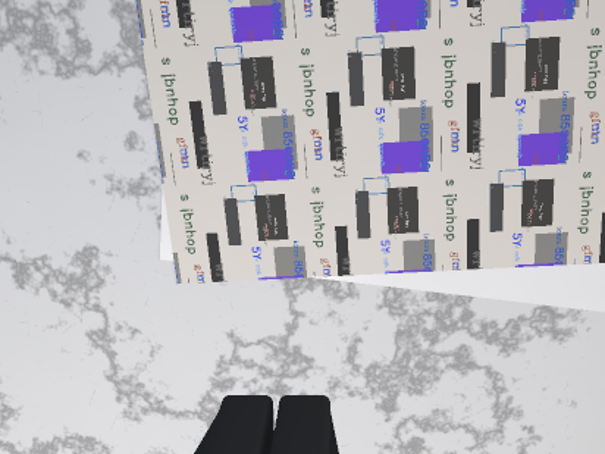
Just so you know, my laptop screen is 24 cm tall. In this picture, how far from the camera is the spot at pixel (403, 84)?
30.8 cm

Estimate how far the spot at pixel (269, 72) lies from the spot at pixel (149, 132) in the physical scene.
8.8 cm

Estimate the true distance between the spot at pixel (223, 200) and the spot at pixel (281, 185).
4 cm

